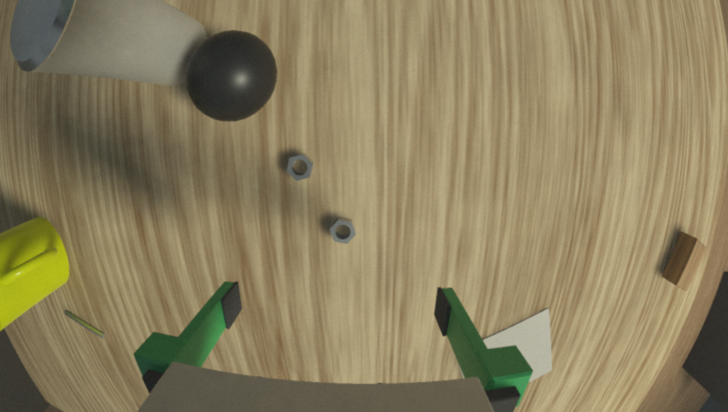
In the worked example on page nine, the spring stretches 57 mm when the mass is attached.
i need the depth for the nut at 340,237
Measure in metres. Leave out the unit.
0.218

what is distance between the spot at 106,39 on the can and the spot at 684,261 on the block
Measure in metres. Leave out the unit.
0.519

